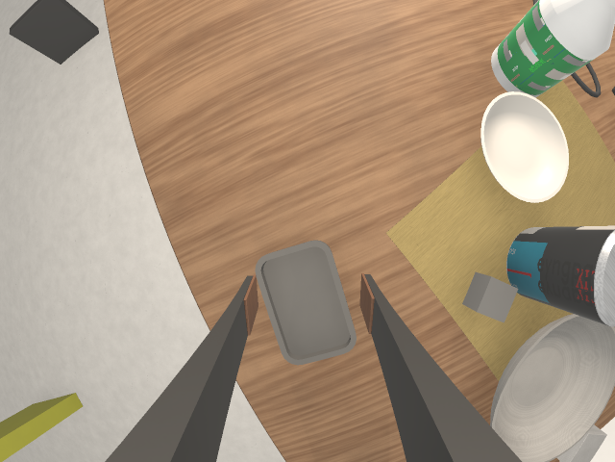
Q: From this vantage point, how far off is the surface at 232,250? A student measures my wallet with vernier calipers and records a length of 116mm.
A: 269mm
